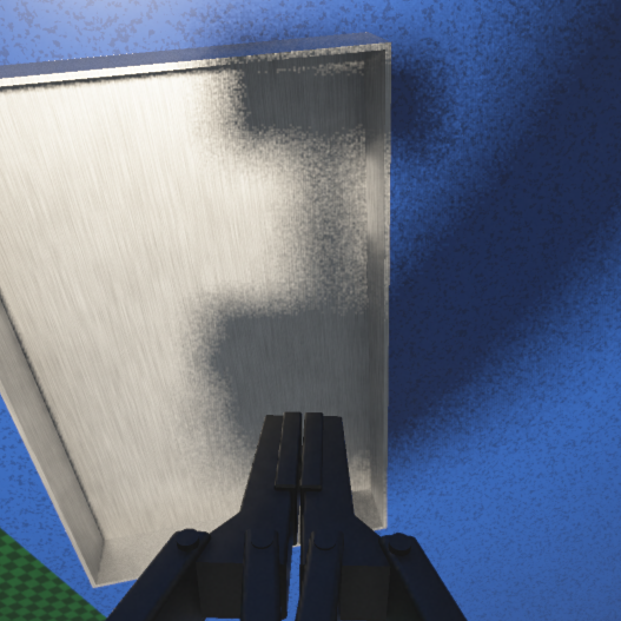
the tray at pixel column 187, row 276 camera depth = 10.2 inches
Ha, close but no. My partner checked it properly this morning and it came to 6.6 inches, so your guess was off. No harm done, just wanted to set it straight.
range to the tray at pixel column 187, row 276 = 6.6 inches
